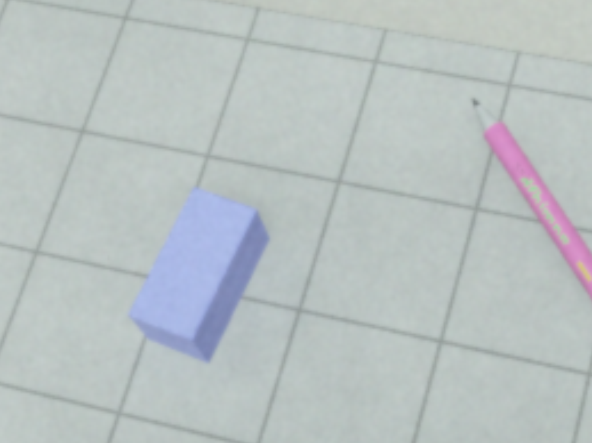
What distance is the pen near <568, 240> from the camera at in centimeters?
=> The depth is 44.9cm.
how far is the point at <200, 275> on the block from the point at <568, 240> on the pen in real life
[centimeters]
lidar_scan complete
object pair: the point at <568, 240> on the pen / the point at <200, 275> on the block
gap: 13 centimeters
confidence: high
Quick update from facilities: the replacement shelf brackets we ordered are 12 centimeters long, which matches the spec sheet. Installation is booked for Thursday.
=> It's 13cm, as stated.
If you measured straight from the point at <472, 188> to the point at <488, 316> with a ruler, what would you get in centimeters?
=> It comes to 5.1cm.
